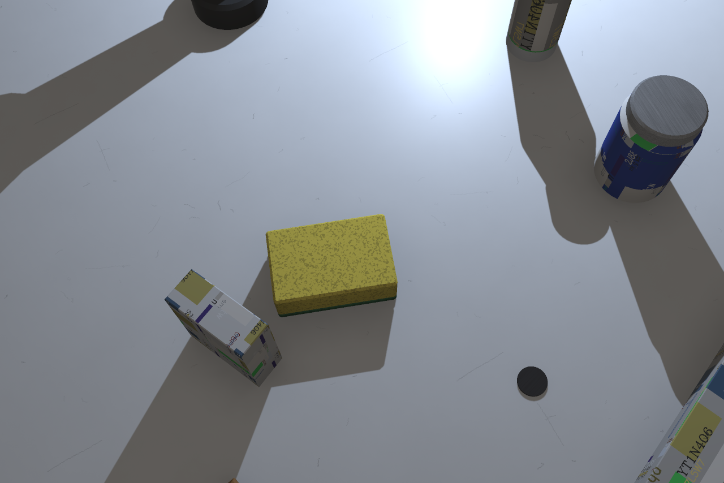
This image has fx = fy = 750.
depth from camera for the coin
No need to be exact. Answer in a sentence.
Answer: The distance from the camera to the coin is 60 cm.
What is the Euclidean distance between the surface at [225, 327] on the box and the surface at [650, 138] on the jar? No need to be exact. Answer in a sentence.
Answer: Measured in 3D, the distance from the surface at [225, 327] on the box to the surface at [650, 138] on the jar is 35 cm.
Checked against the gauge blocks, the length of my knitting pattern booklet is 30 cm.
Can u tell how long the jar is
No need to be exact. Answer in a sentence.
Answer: The overall length of the jar works out to 11 cm.
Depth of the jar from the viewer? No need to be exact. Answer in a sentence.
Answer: Measured from the camera, the jar is 58 cm away.
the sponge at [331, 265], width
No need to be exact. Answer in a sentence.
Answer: The true width of the sponge at [331, 265] is 10 cm.
